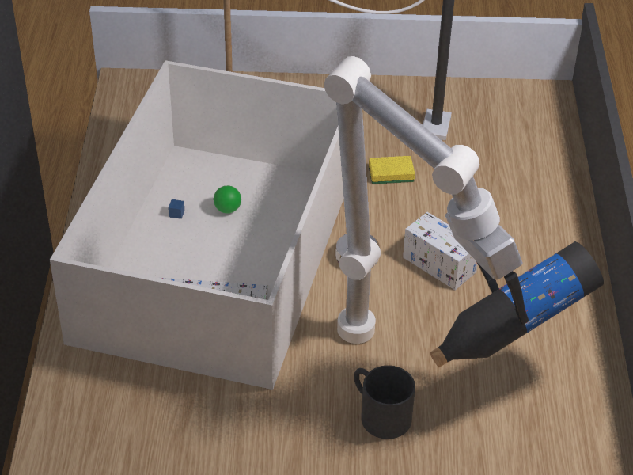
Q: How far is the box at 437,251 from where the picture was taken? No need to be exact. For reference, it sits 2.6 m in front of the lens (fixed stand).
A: 2.6 m
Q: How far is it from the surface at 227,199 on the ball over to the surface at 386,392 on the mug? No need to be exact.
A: 0.6 m
